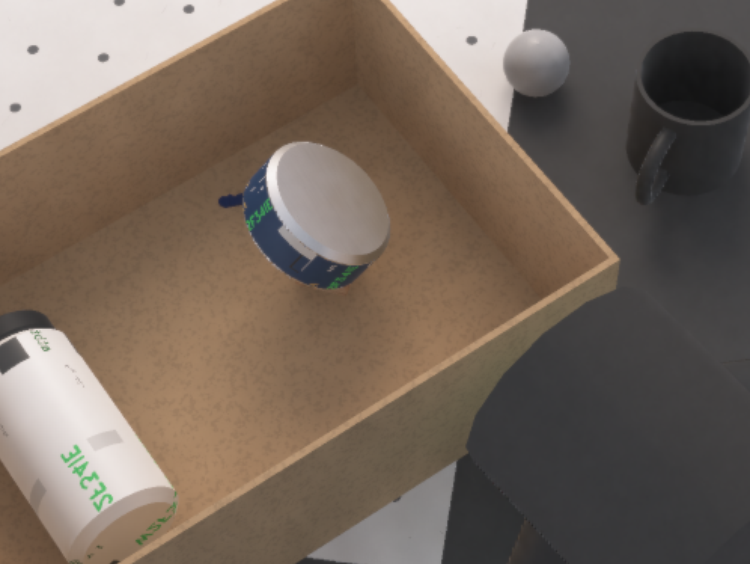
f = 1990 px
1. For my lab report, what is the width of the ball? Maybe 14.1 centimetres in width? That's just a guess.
It measures about 4.1 centimetres.
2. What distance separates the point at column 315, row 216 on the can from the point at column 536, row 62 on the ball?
Just about 20.9 centimetres.
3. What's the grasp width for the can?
Somewhere near 8.1 centimetres.
